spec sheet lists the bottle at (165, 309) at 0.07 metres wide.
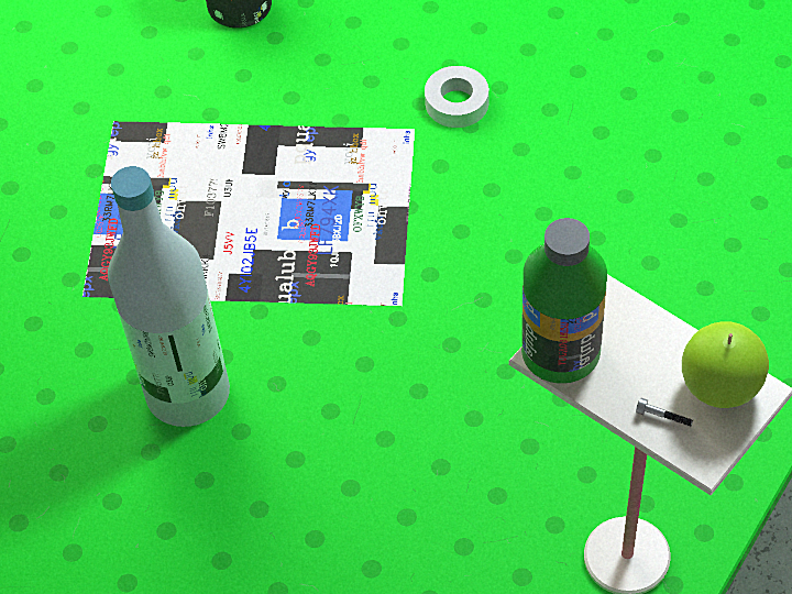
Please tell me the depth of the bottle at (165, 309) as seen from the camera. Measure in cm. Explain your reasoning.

True size ≈ 7.0 cm, as given
Endpoints: (117, 306), (206, 284)
Size in pixels = √((206 − 117)² + (306 − 284)²) = 92 px
Focal length ≈ 1870 px
Depth = focal length × true size ÷ size in pixels = 1870 × 7.0 ÷ 92 = 142.3 cm
